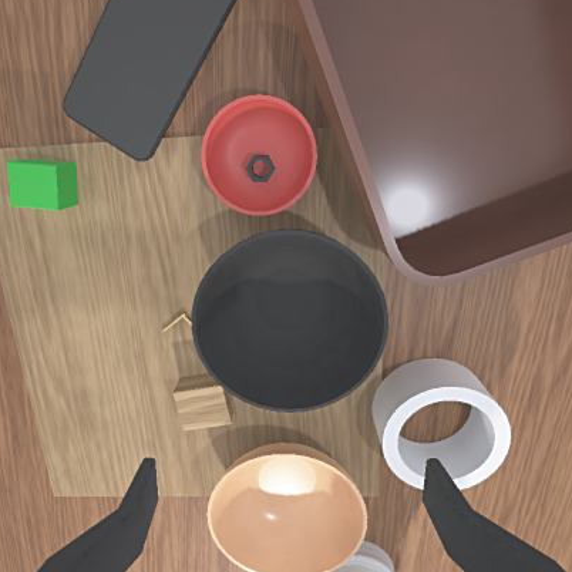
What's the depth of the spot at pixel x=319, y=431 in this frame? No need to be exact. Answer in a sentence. In camera coordinates, the spot at pixel x=319, y=431 has a depth of 17 in.
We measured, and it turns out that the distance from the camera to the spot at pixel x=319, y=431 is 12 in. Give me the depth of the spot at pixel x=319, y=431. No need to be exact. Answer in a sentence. Along the camera's viewing axis, the spot at pixel x=319, y=431 is 12 in out.
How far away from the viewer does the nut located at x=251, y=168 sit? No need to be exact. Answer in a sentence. The range from the camera to the nut located at x=251, y=168 is 10 in.
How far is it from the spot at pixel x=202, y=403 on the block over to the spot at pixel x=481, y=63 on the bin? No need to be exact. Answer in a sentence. In the real scene, the spot at pixel x=202, y=403 on the block and the spot at pixel x=481, y=63 on the bin are separated by 10 in, point to point.
